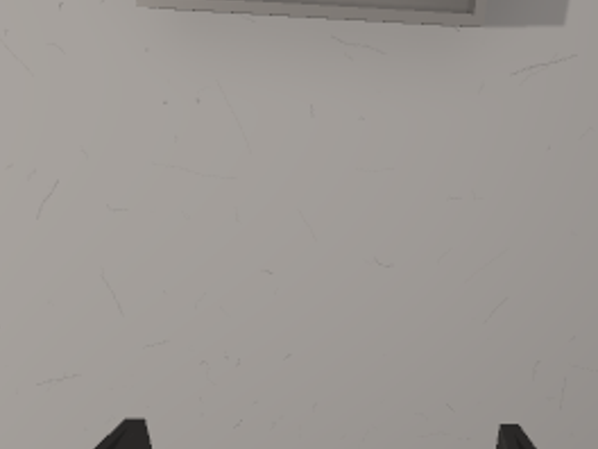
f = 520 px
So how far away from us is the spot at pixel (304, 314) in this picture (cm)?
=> about 32.1 centimeters
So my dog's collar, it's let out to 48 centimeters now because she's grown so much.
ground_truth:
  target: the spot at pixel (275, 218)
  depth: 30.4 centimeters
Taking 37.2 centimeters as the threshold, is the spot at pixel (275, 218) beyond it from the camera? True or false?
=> false
